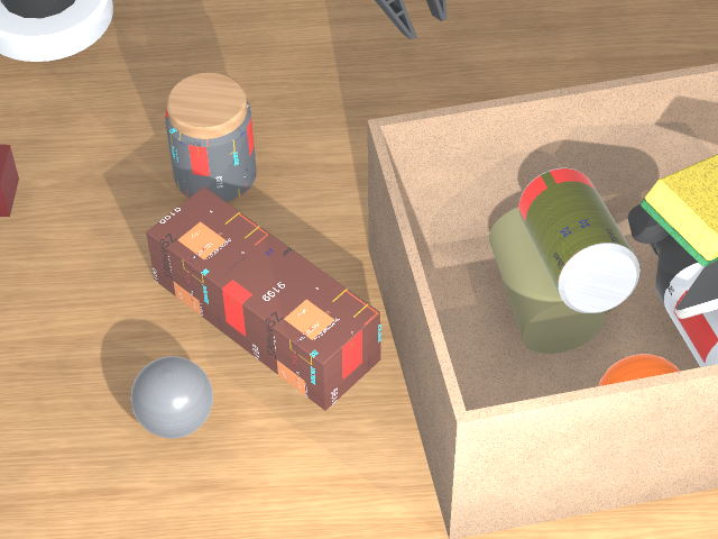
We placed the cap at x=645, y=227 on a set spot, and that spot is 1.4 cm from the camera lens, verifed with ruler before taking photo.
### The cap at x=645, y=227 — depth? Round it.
About 1.4 metres, going by the photo. Is 1.4 cm a typo?

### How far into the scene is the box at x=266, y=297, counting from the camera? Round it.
Close to 1.3 metres.

